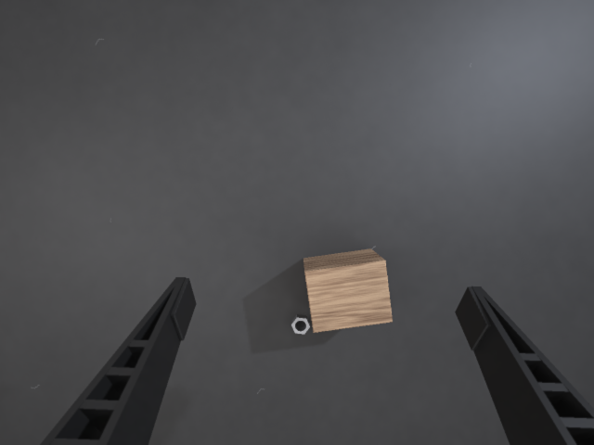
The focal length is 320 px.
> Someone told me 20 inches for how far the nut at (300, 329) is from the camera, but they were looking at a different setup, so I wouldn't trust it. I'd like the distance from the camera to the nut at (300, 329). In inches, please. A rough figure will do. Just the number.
10
